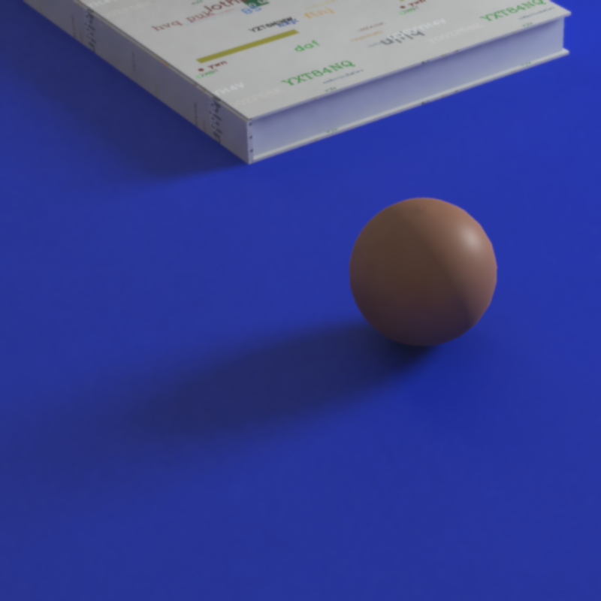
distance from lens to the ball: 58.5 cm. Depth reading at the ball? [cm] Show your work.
Depth = 58.5 cm (given)
Answer: 58.5 cm
